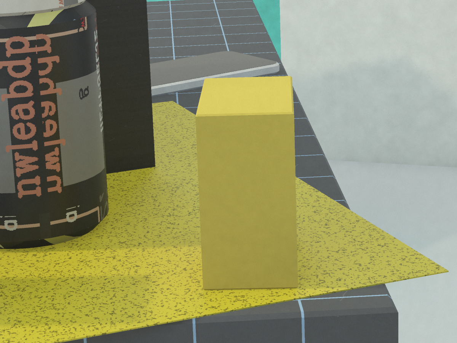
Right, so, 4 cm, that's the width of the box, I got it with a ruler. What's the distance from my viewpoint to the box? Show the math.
Real span ≈ 4.0 cm (given)
Opposite edges: (198, 184), (295, 182)
Span in the image = √((295 − 198)² + (184 − 182)²) = 97 px
Focal length ≈ 1330 px
Distance = focal length × real span ÷ span in the image = 1330 × 4.0 ÷ 97 = 54.8 cm
